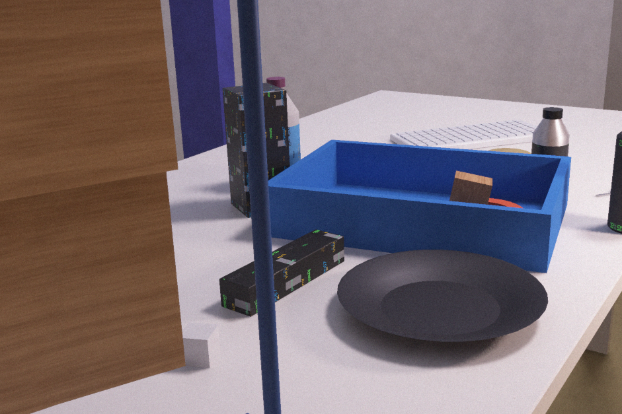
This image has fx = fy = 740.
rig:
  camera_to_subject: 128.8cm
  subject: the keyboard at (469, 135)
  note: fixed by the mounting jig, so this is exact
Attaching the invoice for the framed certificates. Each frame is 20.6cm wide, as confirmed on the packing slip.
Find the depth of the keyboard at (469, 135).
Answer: The camera sees the keyboard at (469, 135) at a depth of 128.8cm.
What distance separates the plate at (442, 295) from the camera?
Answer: The range from the camera to the plate at (442, 295) is 73.8cm.
